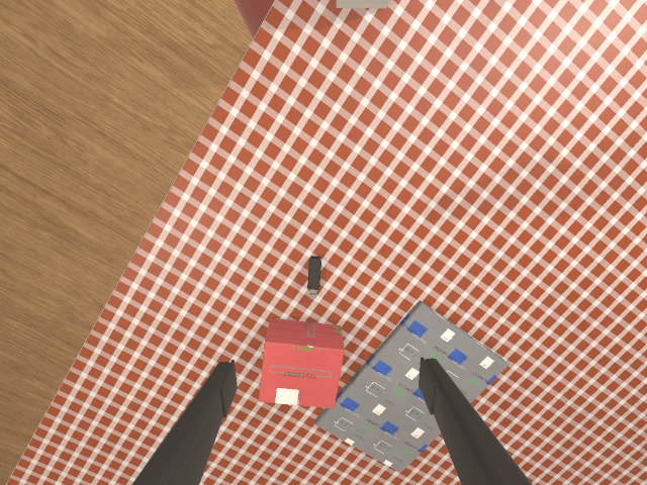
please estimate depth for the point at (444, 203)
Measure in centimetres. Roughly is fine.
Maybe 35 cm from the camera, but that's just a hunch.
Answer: 34
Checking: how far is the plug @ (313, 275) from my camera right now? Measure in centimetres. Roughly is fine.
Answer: 35
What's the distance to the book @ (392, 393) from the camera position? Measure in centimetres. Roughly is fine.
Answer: 40
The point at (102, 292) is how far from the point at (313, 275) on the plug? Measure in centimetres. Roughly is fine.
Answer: 114
